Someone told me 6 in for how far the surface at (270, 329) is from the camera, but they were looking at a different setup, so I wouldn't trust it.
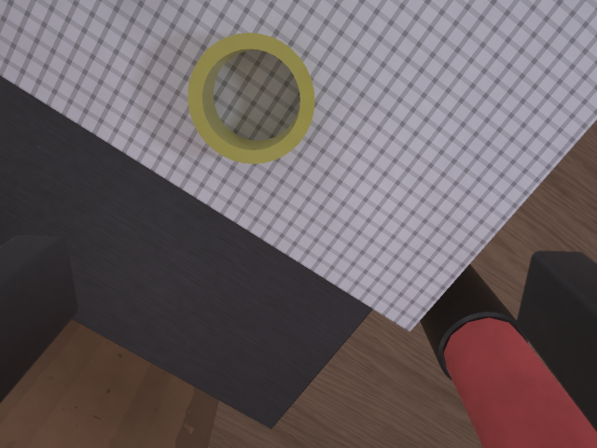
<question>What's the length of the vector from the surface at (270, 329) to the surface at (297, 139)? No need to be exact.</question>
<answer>Approximately 8 in</answer>
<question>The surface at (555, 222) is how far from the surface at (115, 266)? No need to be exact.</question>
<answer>Approximately 46 in</answer>
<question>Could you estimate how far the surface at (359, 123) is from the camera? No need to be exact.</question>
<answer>Approximately 16 in</answer>
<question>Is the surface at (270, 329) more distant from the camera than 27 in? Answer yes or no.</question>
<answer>No</answer>
